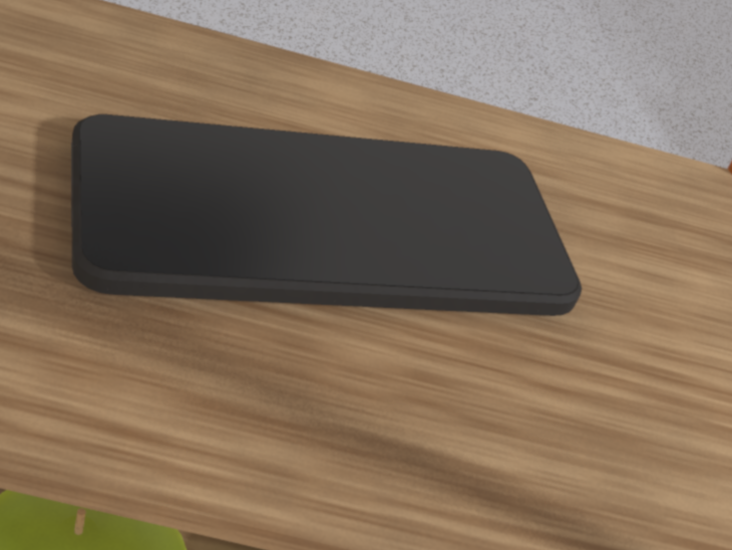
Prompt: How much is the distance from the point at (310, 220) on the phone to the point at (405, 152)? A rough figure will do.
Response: 5 centimetres.

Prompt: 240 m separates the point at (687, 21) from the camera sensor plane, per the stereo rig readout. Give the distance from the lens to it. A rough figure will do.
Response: I think there's been a mix-up: it looks like 238 centimetres, not 240 m.

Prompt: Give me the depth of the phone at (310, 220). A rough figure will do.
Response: 32 centimetres.

